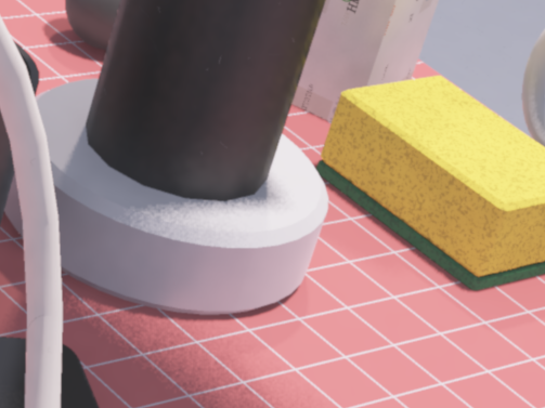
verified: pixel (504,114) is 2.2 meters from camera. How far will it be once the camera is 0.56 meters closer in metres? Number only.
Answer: 1.64
